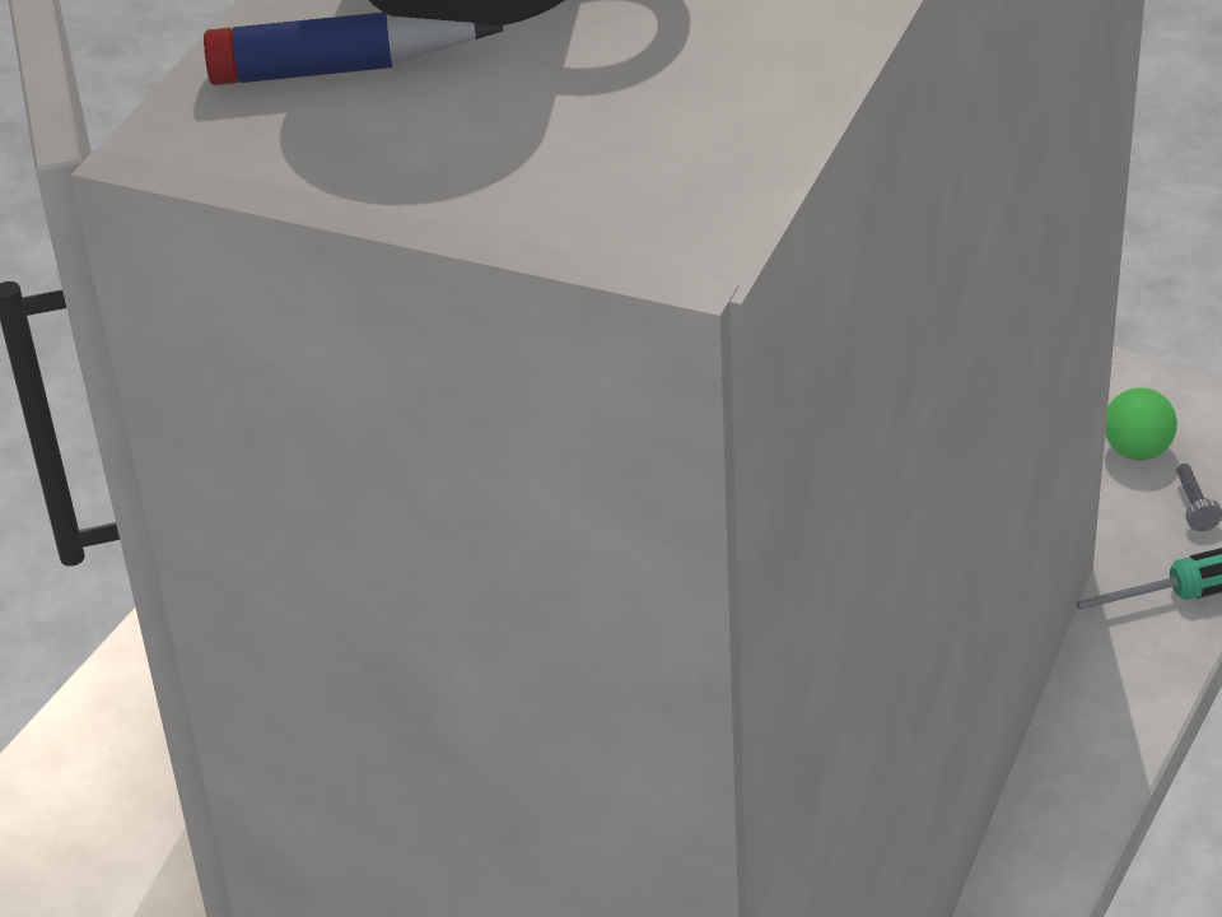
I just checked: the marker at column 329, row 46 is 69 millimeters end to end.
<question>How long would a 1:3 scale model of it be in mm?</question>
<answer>23 millimeters</answer>
